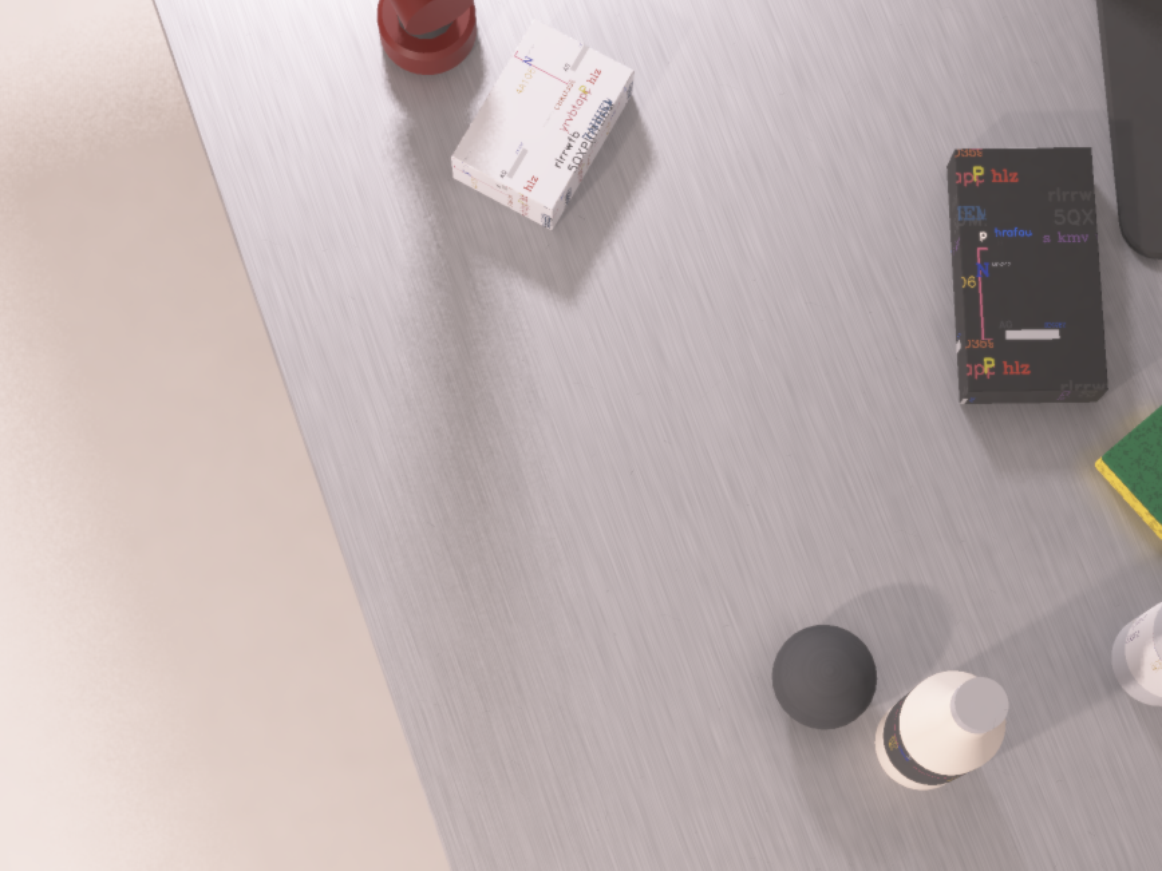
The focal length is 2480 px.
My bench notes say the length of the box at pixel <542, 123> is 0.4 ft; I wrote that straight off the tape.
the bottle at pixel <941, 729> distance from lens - 4.7 ft.
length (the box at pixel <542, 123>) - 0.4 ft.
